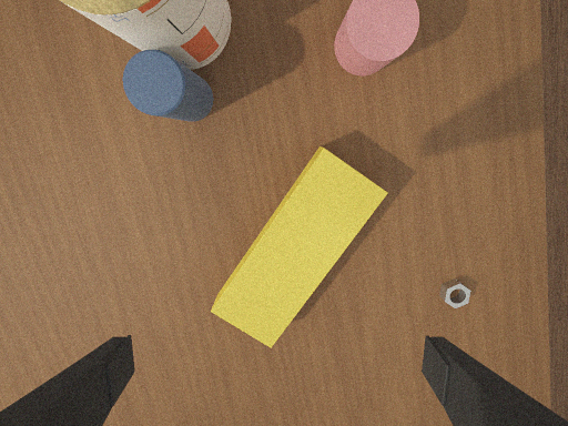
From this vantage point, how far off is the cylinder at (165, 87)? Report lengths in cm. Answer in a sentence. I'd say 18.1 centimeters.
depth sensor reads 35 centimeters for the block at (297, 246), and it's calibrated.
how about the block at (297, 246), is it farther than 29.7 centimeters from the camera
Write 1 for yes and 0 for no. 1
